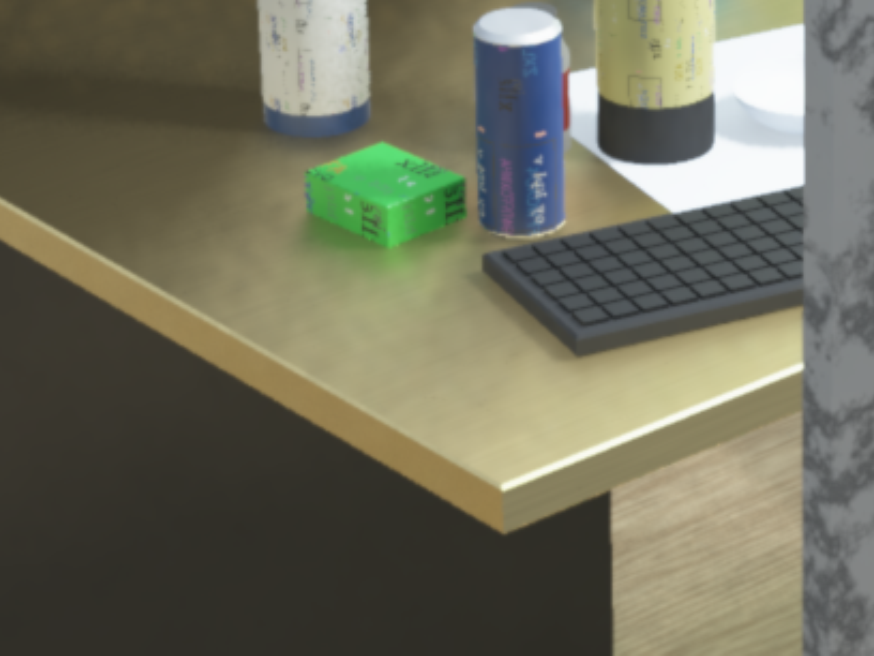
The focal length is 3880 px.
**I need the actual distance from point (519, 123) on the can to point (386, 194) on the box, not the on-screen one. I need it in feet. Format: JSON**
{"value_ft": 0.3}

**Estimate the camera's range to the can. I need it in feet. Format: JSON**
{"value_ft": 7.6}

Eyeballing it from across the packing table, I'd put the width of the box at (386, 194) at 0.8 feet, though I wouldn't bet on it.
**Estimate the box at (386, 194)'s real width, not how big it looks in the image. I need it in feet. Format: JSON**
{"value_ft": 0.3}

